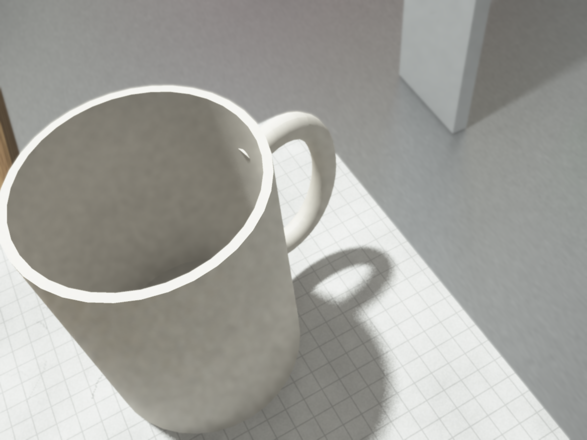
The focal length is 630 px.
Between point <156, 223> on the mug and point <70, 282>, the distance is 4.8 cm.
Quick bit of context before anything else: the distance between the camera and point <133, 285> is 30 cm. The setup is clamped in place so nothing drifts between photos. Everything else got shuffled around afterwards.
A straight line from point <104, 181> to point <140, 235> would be 4.1 cm long.
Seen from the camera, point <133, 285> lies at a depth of 30 cm.
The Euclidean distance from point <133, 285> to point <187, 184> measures 6.4 cm.
